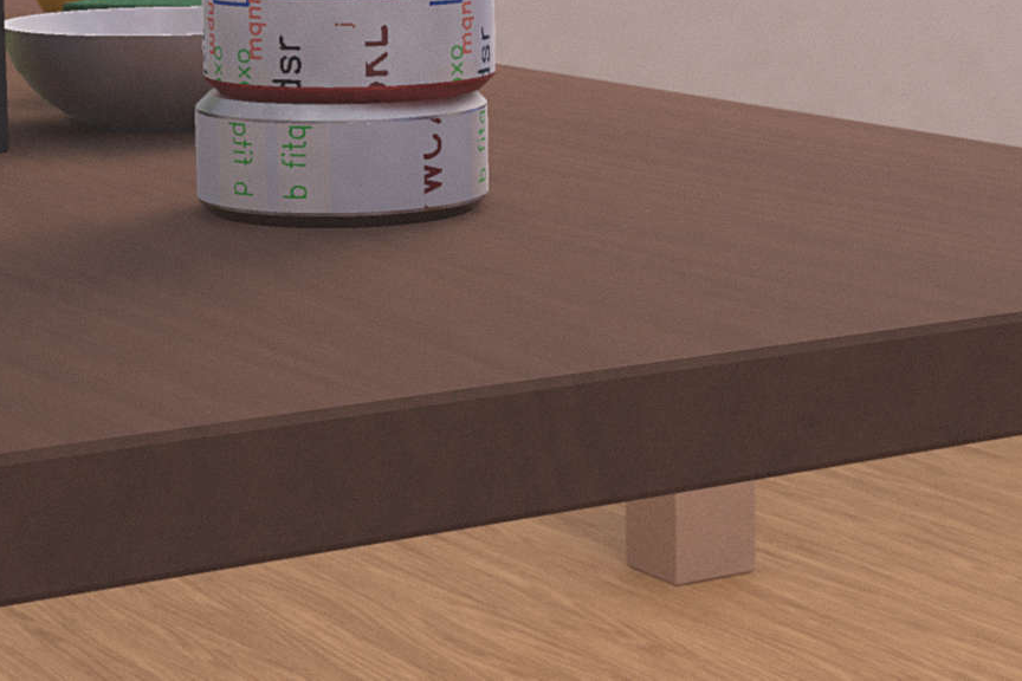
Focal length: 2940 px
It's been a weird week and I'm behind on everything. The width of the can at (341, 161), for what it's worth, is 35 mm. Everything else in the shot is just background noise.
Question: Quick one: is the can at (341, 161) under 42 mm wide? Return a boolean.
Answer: true

